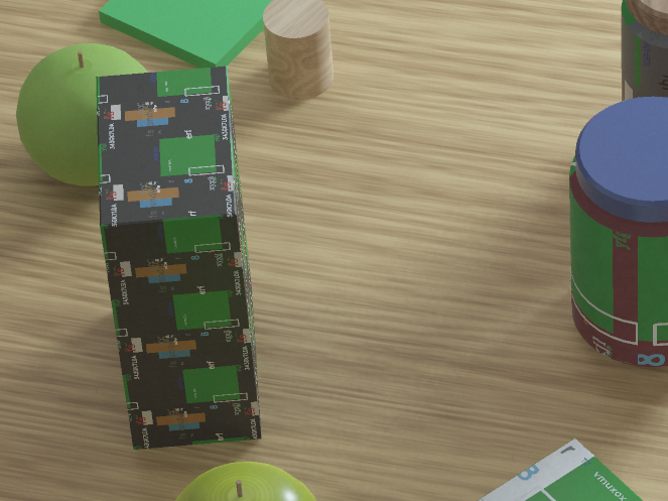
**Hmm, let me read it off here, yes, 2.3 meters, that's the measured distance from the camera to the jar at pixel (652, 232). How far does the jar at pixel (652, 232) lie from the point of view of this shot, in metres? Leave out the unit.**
2.3

